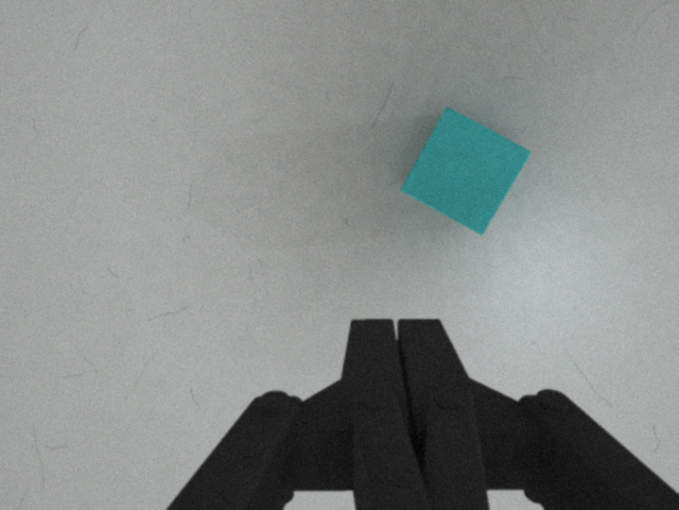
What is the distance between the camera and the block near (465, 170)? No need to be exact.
22cm
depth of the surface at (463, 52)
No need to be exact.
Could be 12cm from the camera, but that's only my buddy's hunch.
24cm
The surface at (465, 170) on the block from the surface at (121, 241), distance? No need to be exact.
16cm
